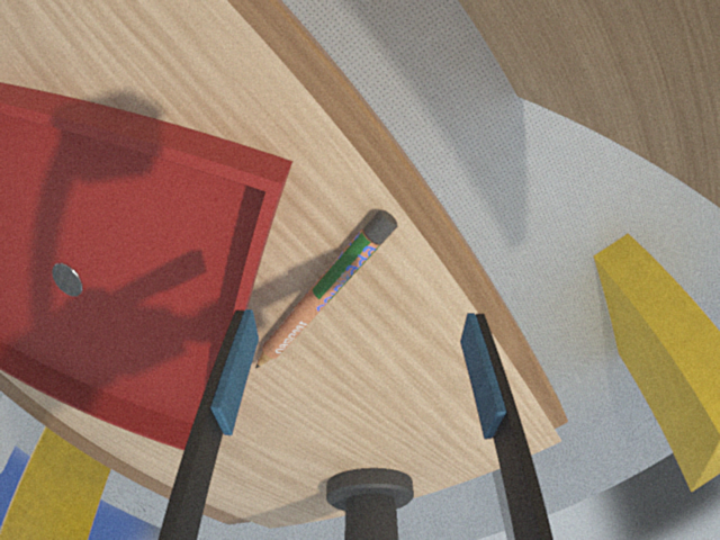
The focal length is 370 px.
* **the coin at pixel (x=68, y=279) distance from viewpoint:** 18.3 centimeters
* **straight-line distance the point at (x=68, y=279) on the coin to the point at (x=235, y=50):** 17.3 centimeters
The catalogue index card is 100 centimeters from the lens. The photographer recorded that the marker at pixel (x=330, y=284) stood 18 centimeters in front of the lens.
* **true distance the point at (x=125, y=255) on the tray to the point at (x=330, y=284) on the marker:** 11.6 centimeters
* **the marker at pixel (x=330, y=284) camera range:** 18 centimeters
